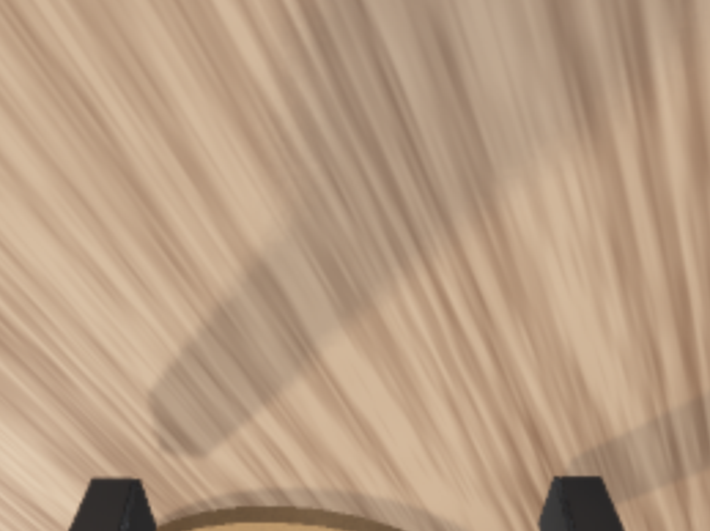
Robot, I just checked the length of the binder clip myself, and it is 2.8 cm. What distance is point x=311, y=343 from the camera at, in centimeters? 10.8
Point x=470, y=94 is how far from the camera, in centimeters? 8.4
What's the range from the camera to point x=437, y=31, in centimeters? 8
